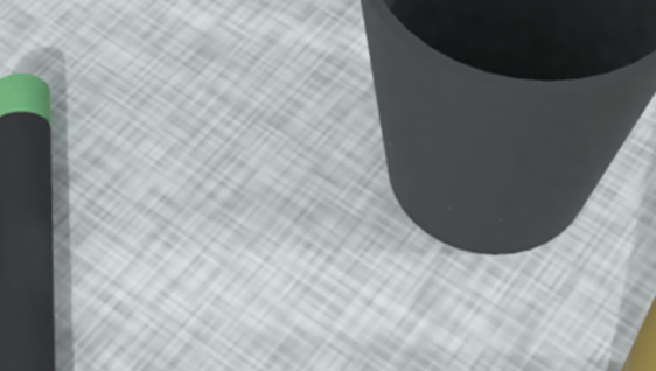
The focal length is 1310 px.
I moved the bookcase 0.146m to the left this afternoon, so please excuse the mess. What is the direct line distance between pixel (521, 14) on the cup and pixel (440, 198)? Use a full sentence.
A string stretched from pixel (521, 14) on the cup to pixel (440, 198) would measure 0.063m.
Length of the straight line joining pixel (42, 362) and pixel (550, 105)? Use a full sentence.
As the crow flies, pixel (42, 362) to pixel (550, 105) is 0.143m.
